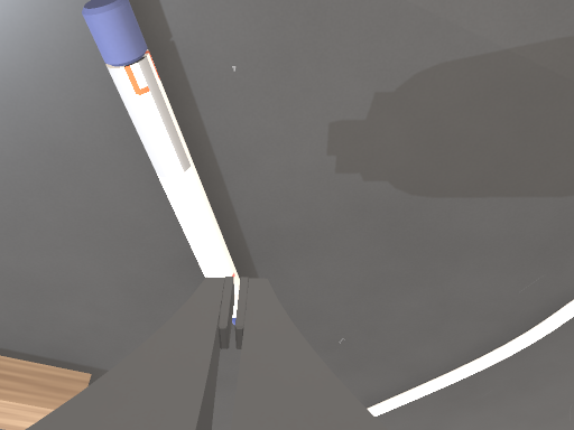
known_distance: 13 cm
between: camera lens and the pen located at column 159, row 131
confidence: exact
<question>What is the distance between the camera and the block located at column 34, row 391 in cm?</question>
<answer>20.9cm.</answer>
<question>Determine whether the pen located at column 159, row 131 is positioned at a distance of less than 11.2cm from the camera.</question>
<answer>No.</answer>
